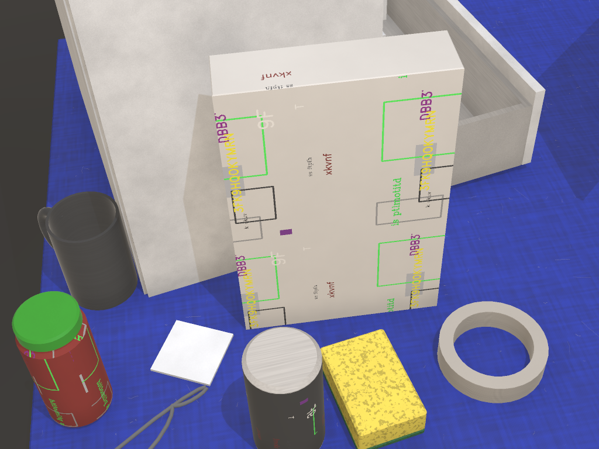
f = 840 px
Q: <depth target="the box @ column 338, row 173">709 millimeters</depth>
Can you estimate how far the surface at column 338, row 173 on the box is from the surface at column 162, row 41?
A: 180 millimeters.
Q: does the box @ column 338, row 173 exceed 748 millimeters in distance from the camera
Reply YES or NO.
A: NO.
